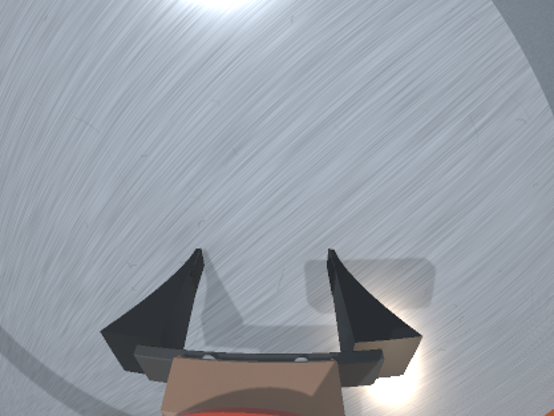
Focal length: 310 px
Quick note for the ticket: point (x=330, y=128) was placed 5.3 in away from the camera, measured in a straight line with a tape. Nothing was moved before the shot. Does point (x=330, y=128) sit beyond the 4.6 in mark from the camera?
Yes
